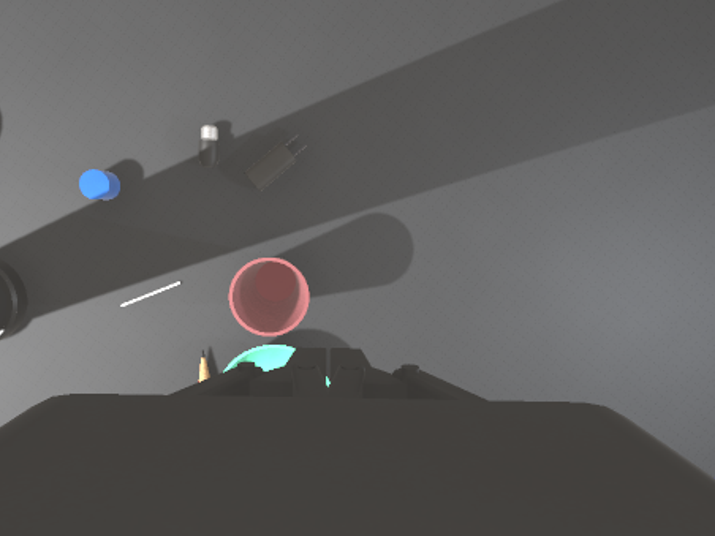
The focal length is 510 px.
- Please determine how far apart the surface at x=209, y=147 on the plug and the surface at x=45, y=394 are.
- 30 centimetres
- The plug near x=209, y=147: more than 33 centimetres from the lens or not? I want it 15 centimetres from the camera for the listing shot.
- yes
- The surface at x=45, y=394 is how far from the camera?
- 49.3 centimetres
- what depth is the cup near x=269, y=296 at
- 50 centimetres
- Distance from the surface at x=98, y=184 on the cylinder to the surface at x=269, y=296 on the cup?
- 18.9 centimetres
